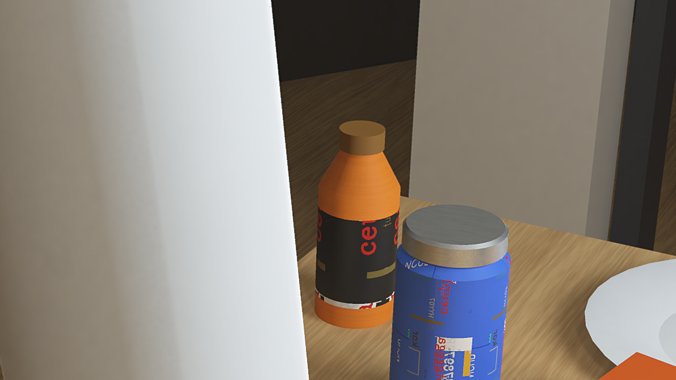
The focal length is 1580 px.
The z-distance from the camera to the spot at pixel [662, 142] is 112 in.
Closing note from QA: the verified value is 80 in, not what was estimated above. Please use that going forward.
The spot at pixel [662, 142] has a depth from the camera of 80 in.
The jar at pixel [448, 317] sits 25 in from the camera.
